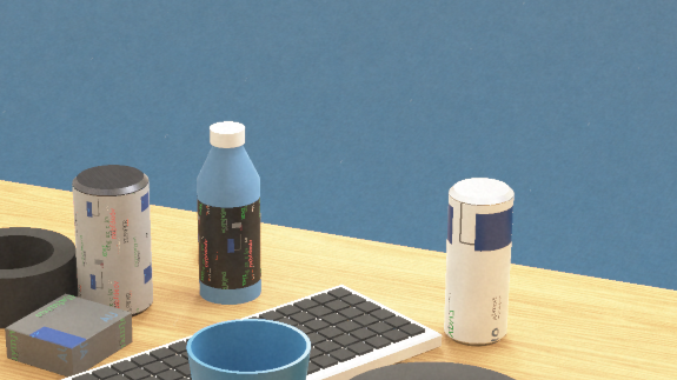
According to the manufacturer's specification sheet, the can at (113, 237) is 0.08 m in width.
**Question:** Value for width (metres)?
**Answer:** 0.08

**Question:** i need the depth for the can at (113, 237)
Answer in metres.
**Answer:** 2.14

